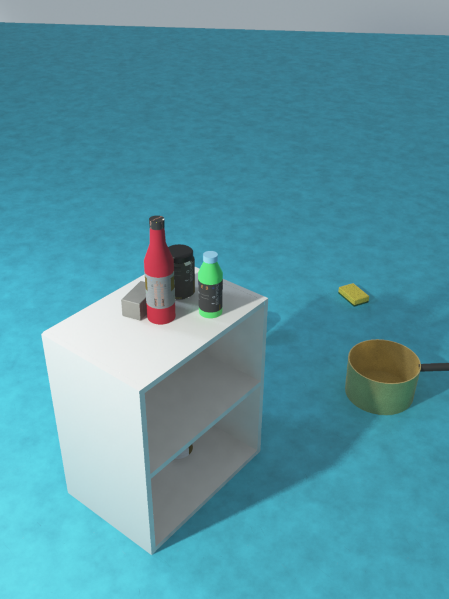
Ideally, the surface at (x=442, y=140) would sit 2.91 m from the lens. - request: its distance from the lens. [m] About 3.72 m
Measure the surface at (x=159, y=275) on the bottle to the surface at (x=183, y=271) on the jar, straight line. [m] About 0.11 m
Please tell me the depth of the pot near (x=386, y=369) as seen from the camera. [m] About 2.06 m
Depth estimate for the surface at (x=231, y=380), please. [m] About 1.66 m
